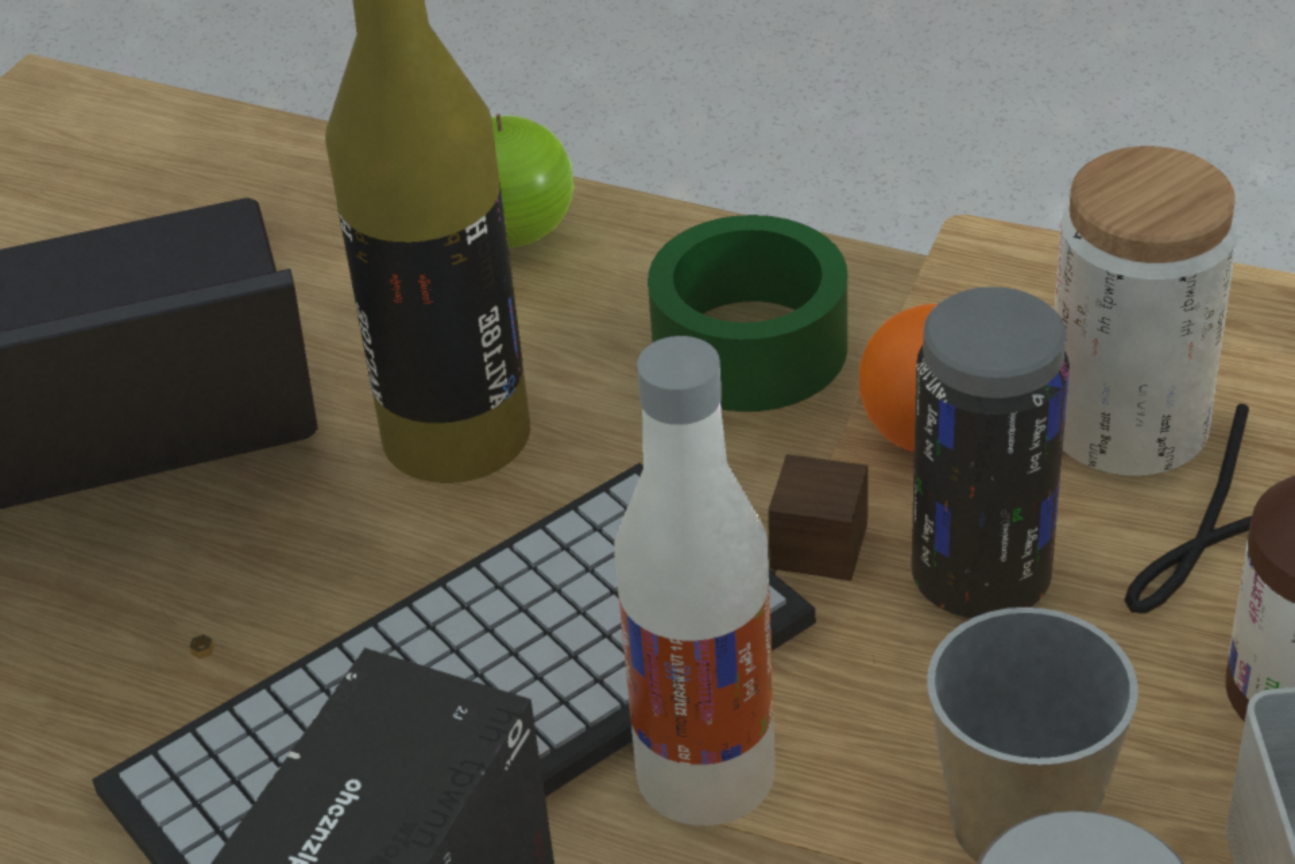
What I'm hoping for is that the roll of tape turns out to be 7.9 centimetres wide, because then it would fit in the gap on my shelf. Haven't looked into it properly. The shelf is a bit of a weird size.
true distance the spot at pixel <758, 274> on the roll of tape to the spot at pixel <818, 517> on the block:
20.9 centimetres.
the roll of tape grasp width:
9.9 centimetres.
